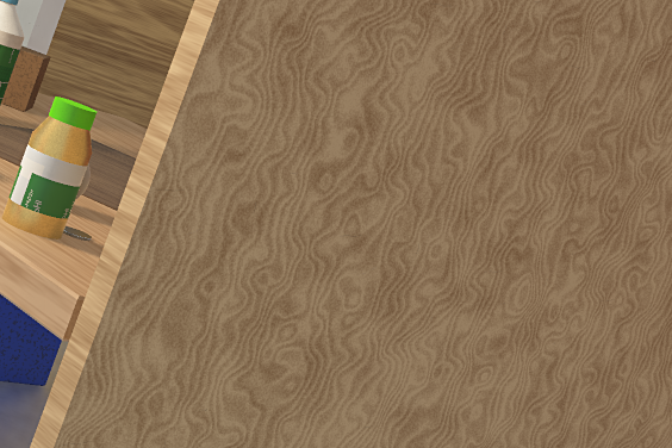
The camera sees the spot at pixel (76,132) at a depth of 92.8 cm.
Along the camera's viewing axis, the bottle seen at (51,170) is 92.3 cm out.
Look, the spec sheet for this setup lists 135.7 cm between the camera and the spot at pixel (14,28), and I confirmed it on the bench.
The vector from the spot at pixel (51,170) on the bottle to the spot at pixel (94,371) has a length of 19.2 cm.
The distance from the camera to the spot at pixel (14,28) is 135.7 cm.
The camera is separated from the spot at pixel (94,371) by 78.2 cm.
